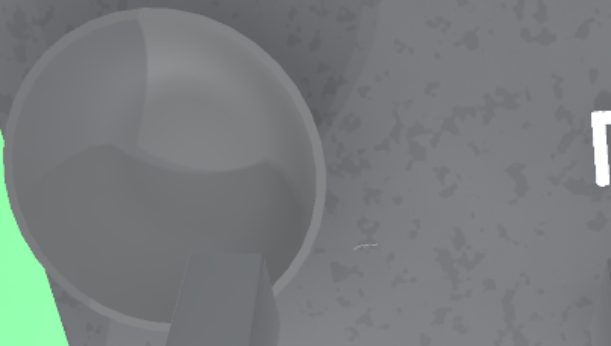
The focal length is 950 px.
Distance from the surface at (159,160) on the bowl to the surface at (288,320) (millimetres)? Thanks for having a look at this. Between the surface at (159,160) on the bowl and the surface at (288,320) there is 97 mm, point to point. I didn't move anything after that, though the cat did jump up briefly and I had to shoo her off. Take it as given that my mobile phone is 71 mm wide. 97 millimetres
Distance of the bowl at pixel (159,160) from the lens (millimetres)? 449 millimetres
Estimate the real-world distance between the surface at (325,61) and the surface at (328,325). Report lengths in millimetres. 126 millimetres
